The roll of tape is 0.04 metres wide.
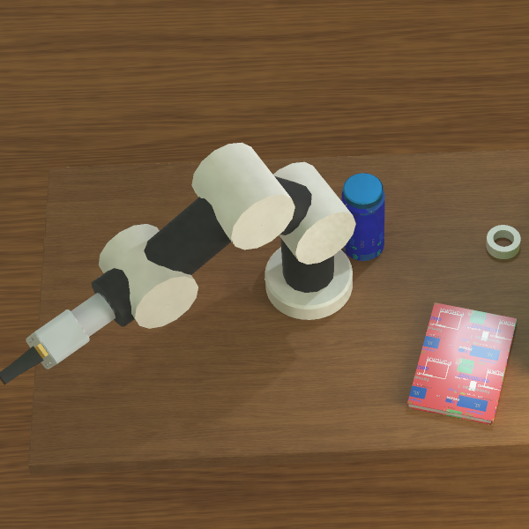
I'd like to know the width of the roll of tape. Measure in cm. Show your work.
Real size = 4.0 cm (given)
So the width is 4.0 cm.
